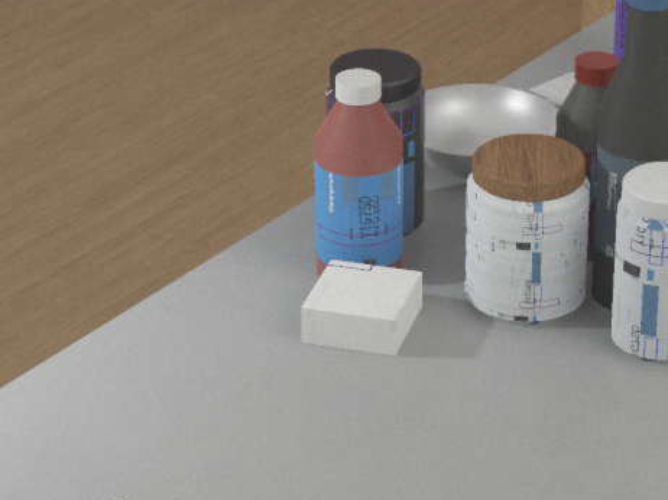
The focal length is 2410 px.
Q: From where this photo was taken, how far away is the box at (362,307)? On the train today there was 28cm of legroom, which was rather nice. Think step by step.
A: Physical size ≈ 7.4 cm
Opposite edges: (306, 300), (415, 315)
Size in pixels = sqrt((415 - 306)^2 + (315 - 300)^2) = 110 px
Distance from the camera = focal length * physical size / size in pixels = 2410 * 7.4 / 110 = 162.1 cm
